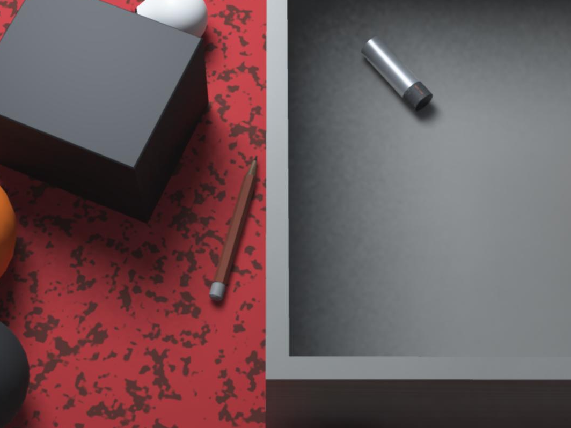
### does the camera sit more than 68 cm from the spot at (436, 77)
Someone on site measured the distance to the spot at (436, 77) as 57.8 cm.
no

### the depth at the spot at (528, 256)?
The camera is 54.2 cm from the spot at (528, 256).

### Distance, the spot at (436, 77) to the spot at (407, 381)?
20.2 cm

